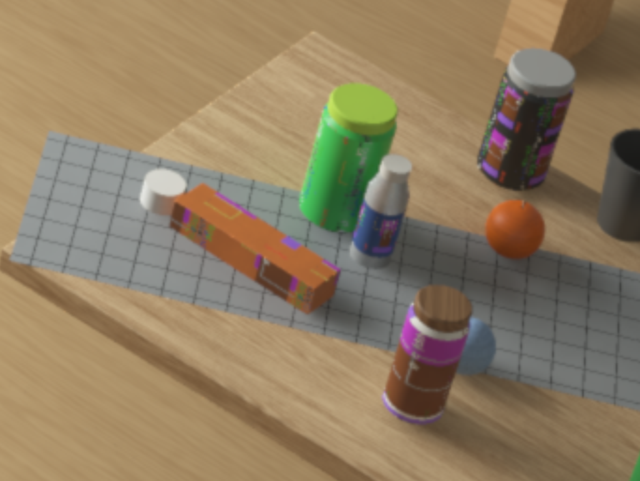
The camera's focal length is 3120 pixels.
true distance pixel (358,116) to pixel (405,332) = 0.27 m
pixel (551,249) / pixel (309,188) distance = 0.27 m
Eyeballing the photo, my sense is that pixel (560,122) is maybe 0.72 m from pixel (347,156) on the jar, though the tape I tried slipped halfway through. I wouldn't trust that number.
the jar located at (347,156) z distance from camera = 3.12 m
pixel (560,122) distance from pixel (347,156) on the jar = 0.27 m
